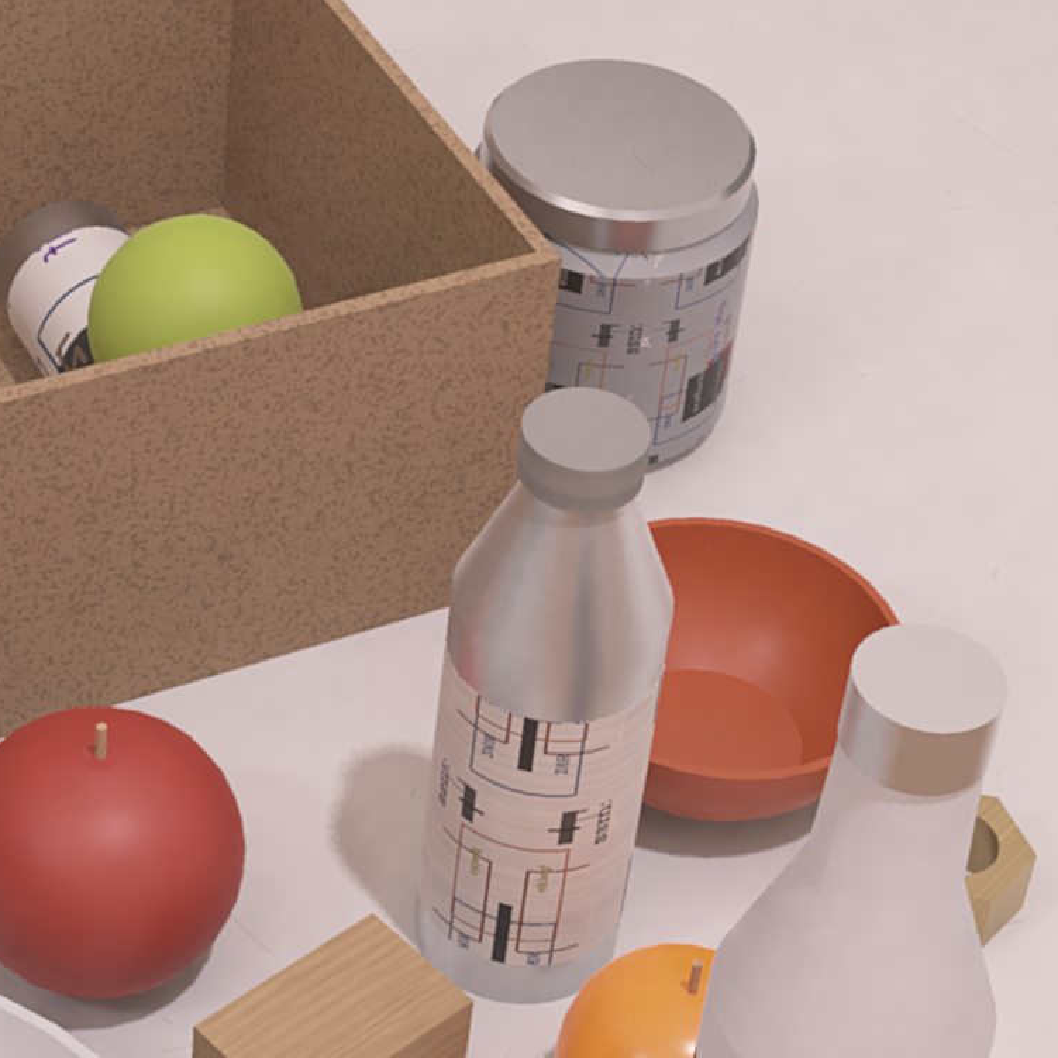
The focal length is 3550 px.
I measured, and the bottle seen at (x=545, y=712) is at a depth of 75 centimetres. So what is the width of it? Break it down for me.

Depth ≈ 75.0 cm, as given
Endpoints: (441, 682), (655, 708)
Apparent size = √((655 − 441)² + (708 − 682)²) = 216 px
Physical size = depth × apparent size ÷ focal length = 75.0 × 216 ÷ 3550 = 4.6 cm
